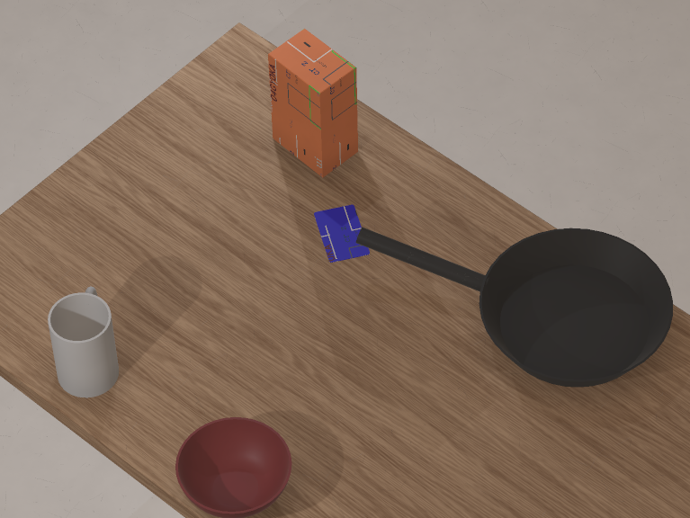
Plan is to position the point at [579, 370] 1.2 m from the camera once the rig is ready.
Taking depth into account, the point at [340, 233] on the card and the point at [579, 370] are 0.37 m apart.
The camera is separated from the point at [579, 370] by 3.27 m.
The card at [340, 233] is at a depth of 3.41 m.
